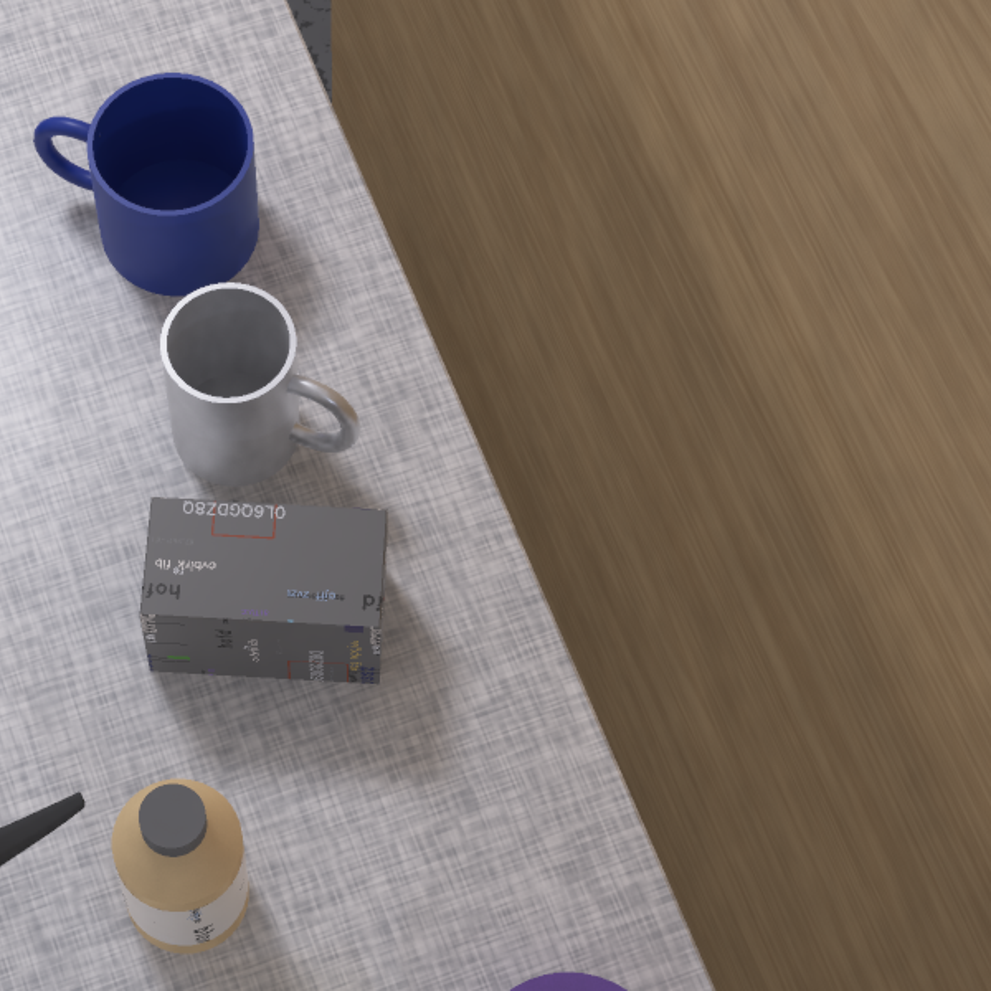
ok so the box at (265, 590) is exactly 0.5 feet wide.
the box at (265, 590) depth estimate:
5.7 feet.
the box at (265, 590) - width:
0.5 feet.
